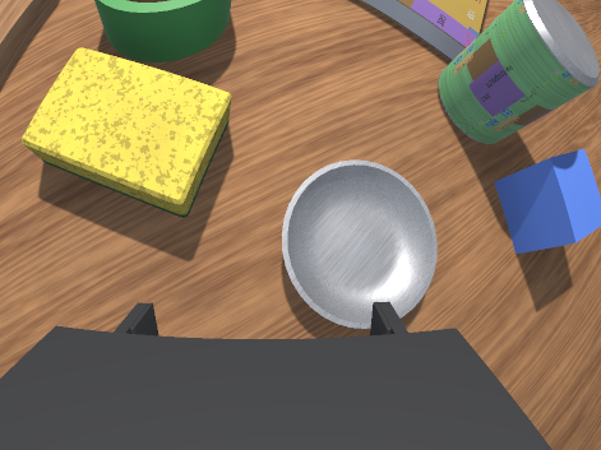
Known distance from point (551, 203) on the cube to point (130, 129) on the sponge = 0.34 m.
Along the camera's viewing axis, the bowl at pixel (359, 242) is 0.27 m out.
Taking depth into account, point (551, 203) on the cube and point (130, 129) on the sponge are 0.34 m apart.
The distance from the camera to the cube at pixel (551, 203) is 0.26 m.
